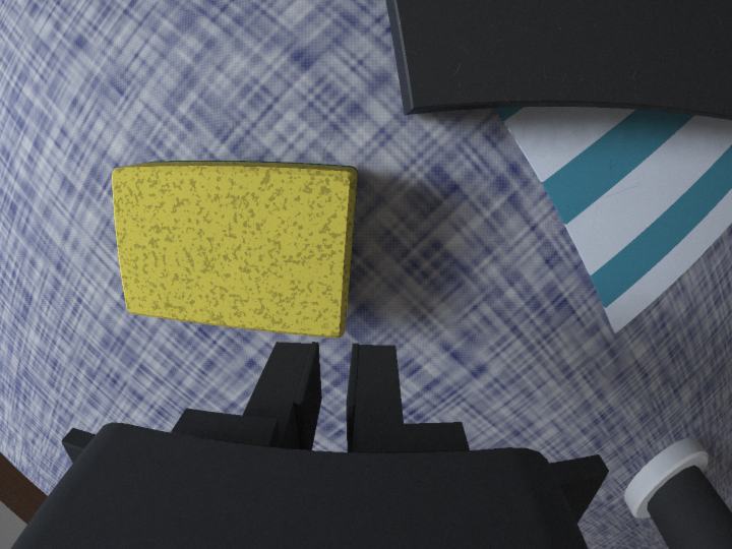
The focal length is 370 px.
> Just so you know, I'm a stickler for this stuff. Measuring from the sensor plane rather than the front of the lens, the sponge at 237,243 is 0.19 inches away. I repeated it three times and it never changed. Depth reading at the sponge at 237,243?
That 0.19 inches doesn't fit this picture. I'd estimate 5 inches.
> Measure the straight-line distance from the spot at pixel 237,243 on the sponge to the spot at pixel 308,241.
1 inch.
